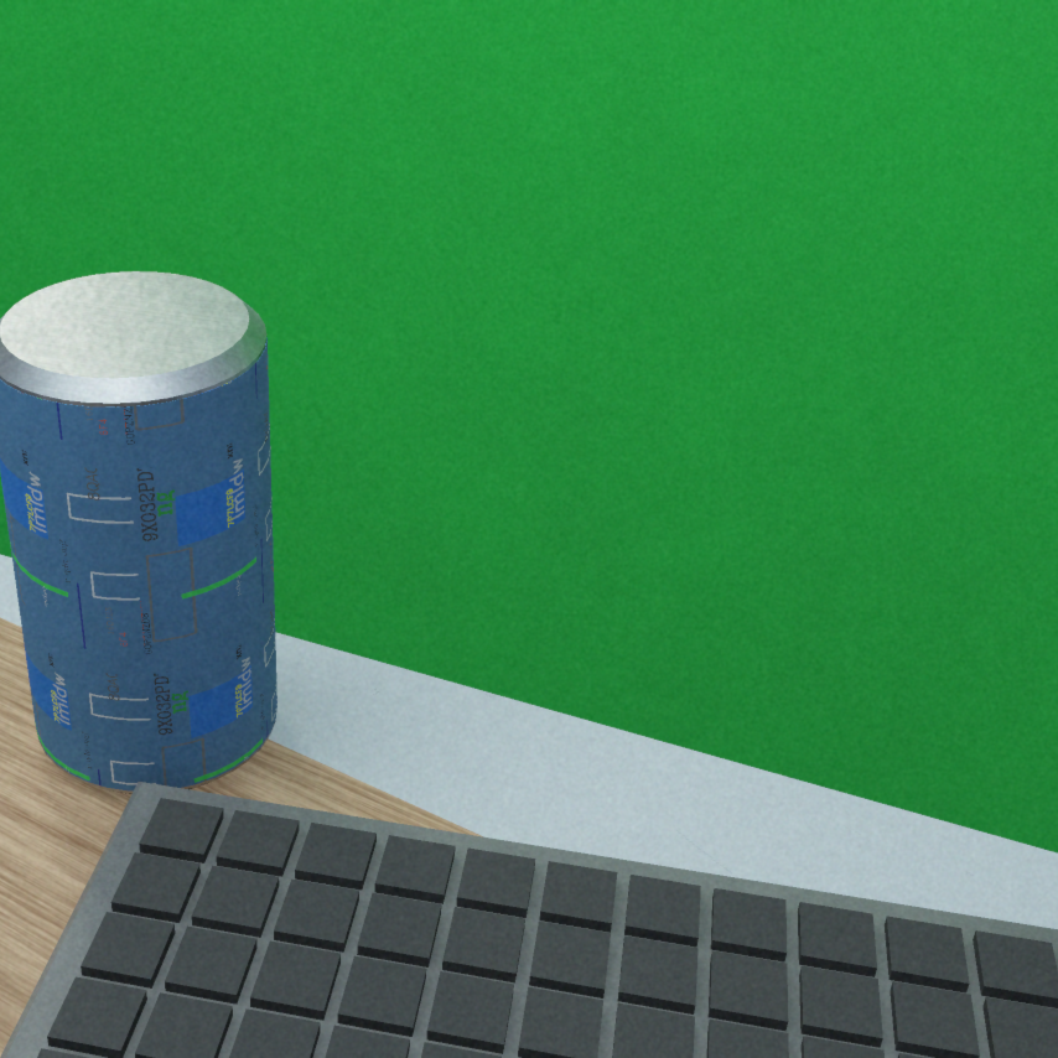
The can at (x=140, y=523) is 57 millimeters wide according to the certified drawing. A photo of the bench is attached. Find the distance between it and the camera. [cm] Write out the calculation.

True span: about 5.7 cm (as stated)
Edge pixels: (10, 542), (272, 520)
Span in pixels = sqrt((272 - 10)^2 + (542 - 520)^2) = 263 px
Focal length: about 1530 px
Distance from the camera = focal length * true span / span in pixels = 1530 * 5.7 / 263 = 33.2 cm
